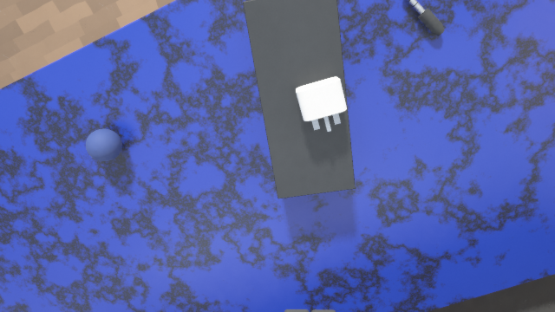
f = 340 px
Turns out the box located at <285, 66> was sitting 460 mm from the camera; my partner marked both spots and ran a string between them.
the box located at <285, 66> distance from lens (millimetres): 460
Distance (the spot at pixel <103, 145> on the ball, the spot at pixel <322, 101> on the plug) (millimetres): 350
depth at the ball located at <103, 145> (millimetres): 532
